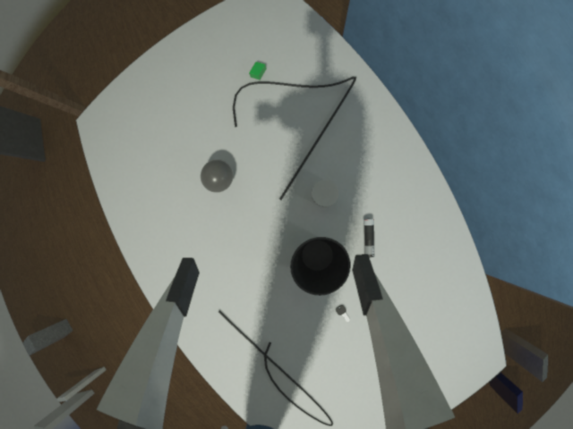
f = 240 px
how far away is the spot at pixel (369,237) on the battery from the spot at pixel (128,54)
227.6 cm

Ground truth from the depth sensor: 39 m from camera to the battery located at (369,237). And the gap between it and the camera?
I think there's been a mix-up: it looks like 38.9 cm, not 39 m.

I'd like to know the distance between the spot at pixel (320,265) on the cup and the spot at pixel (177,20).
215.8 cm

